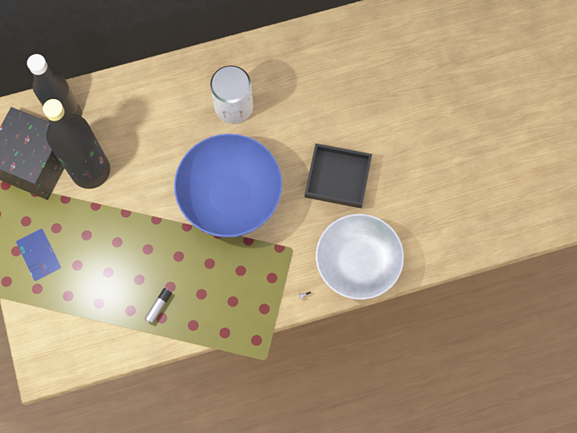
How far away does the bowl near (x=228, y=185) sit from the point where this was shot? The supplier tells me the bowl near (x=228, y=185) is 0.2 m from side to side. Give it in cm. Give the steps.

Real size = 20.0 cm, as given
Edge pixels: (174, 185), (282, 185)
Size in the image = 282 − 174 = 108 px
Focal length ≈ 990 px
Distance = focal length × real size ÷ size in the image = 990 × 20.0 ÷ 108 = 183.3 cm
